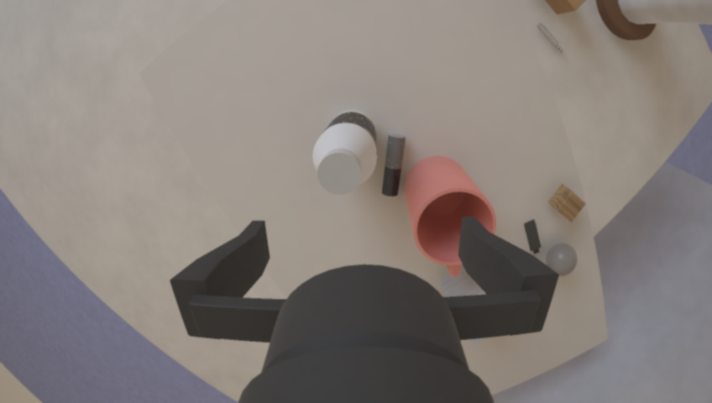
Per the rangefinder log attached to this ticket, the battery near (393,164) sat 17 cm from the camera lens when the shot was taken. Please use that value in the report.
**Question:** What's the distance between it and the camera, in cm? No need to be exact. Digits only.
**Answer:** 17

